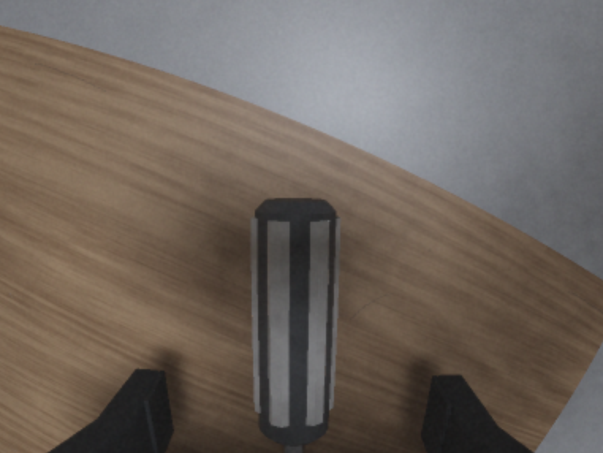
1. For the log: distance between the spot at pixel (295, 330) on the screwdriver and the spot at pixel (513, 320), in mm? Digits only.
82
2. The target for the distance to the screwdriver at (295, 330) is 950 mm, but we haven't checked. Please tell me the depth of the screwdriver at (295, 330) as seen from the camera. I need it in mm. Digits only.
119
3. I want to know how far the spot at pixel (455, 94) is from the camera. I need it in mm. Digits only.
134
